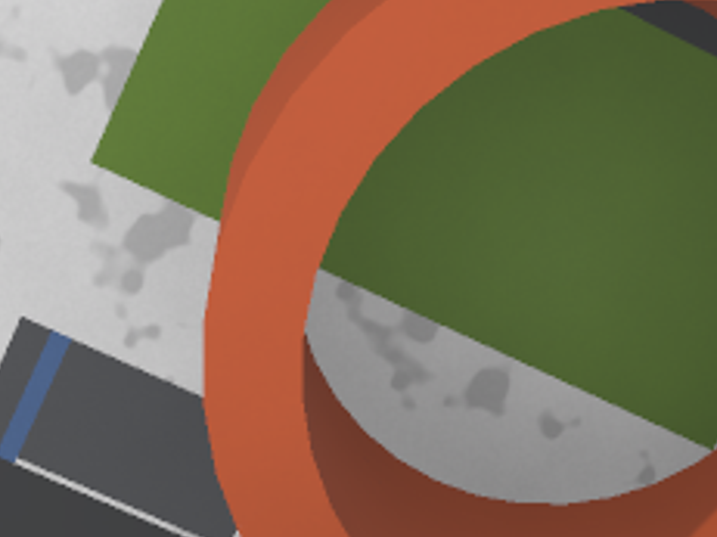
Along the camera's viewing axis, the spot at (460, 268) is 18.1 cm out.
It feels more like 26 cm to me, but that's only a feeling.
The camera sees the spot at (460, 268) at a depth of 18.1 cm.
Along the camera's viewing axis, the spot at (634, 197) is 18 cm out.
